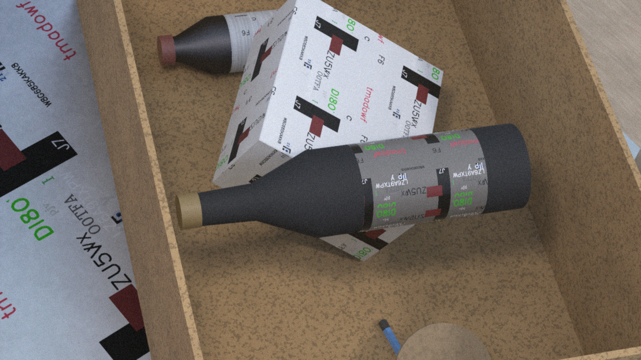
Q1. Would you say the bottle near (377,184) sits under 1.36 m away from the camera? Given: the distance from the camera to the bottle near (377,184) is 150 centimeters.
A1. no

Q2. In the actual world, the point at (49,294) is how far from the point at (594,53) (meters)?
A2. roughly 1.95 m

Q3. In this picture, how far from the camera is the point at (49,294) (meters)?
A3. roughly 1.62 m

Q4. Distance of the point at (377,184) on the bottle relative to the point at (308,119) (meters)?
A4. roughly 0.13 m

